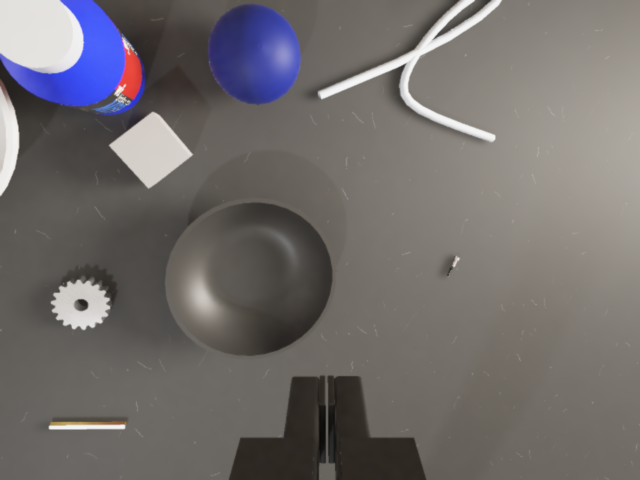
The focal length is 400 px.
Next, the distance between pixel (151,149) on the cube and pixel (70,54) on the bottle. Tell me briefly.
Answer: Roughly 83 millimeters in a straight line.
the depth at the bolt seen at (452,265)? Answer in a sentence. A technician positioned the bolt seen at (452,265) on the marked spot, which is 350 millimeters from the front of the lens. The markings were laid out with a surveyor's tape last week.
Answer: I'll go with the given 350 millimeters.
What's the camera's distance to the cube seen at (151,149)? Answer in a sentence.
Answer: The depth is 243 millimeters.
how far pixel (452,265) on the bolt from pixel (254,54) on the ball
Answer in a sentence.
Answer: I get 234 millimeters.
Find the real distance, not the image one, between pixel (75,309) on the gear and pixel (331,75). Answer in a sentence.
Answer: I get 243 millimeters.
